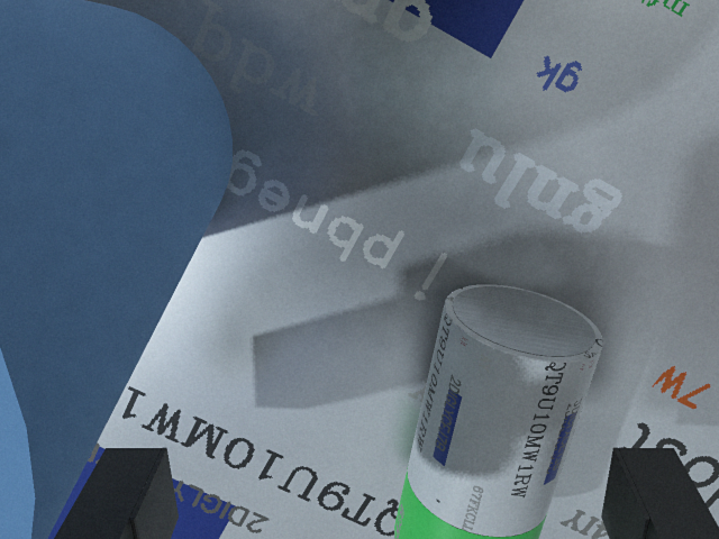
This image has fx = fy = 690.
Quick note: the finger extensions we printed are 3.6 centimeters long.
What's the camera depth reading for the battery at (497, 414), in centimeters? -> 13
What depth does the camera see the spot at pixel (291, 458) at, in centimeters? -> 17.9
